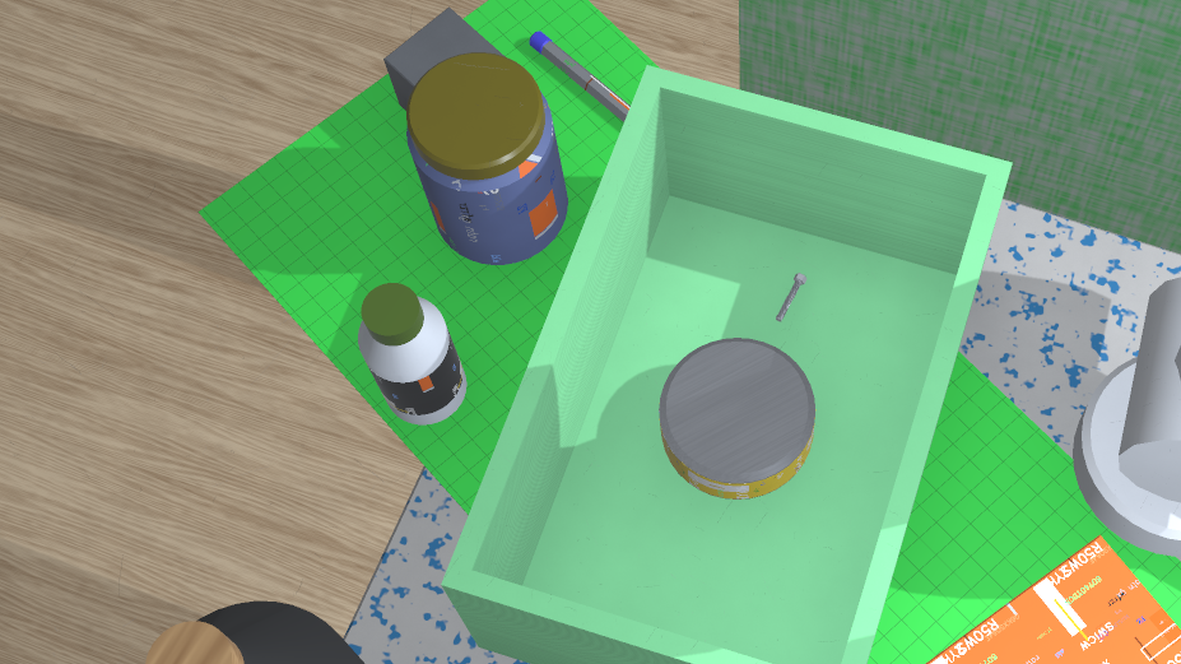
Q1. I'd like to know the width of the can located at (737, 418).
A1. About 8.3 centimeters.

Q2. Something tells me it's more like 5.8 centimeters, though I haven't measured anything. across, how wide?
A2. That'd be about 8.3 centimeters.

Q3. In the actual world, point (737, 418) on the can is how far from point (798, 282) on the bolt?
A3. The distance is about 10.7 centimeters.

